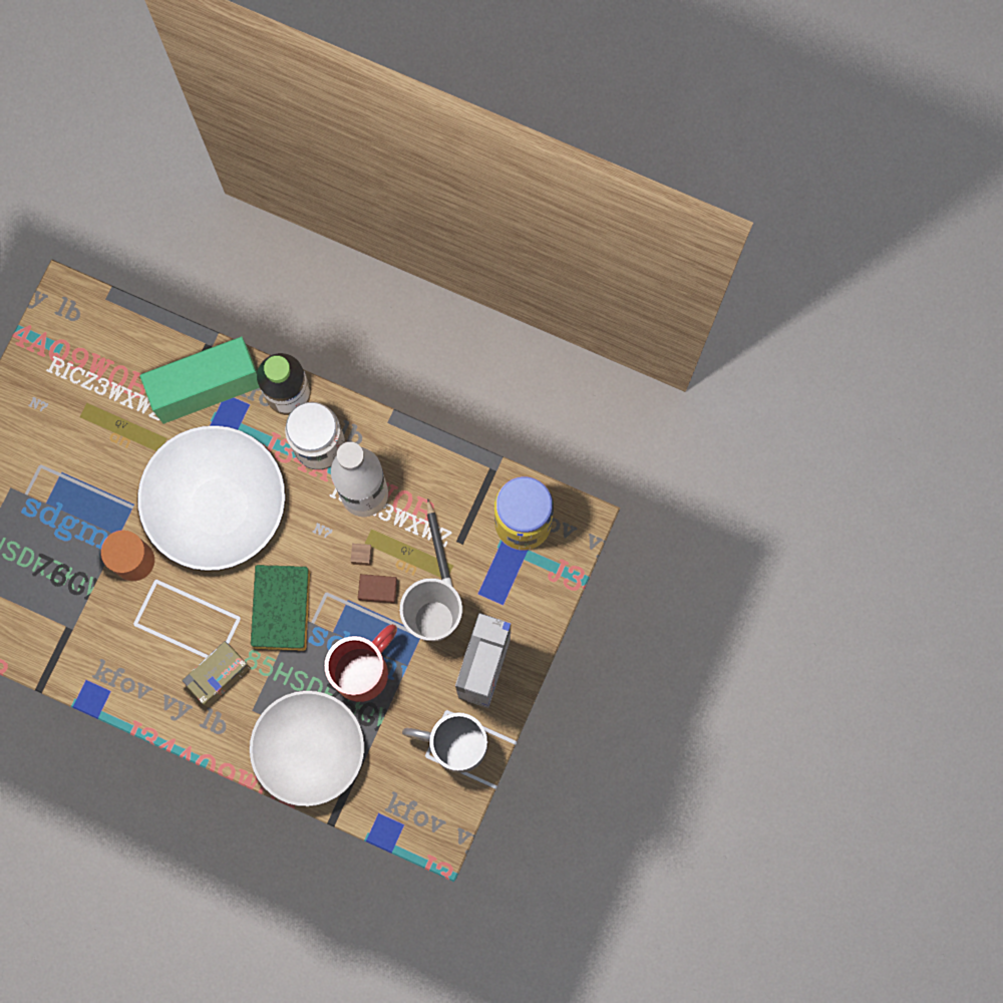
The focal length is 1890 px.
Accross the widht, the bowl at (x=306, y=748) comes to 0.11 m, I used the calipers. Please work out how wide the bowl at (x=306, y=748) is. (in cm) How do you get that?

True span = 11.0 cm (as stated)
So the width is 11.0 cm.
